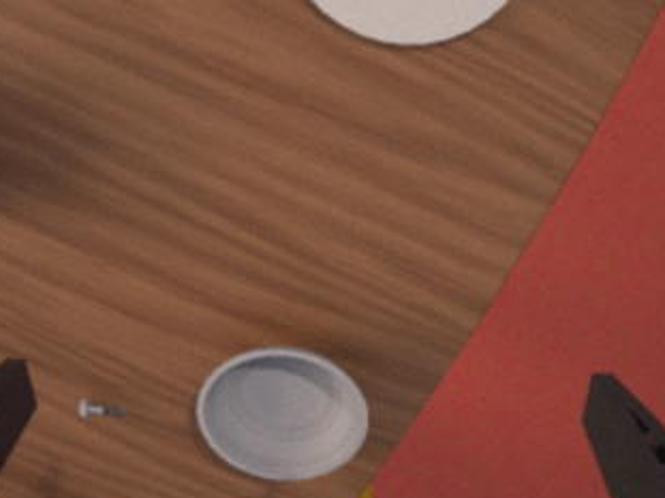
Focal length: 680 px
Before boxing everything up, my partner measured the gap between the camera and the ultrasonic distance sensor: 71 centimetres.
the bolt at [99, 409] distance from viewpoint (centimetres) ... 32.6
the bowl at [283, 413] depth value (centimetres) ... 32.6
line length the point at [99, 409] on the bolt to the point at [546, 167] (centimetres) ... 24.5
